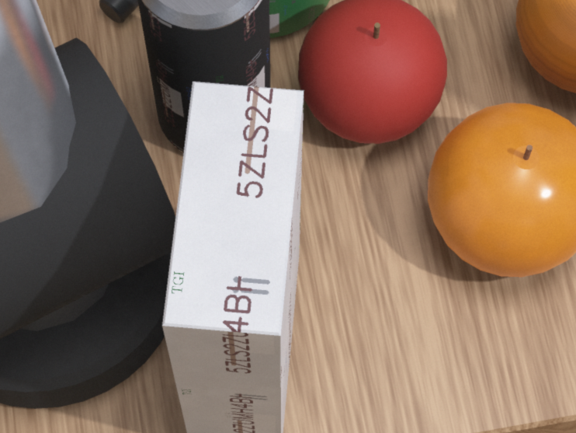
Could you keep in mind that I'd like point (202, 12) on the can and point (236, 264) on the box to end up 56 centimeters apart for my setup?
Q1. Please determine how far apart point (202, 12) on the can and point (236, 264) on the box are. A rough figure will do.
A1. Somewhere around 12 centimeters.

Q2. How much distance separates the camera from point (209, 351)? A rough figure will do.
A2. I'd estimate 55 centimeters.

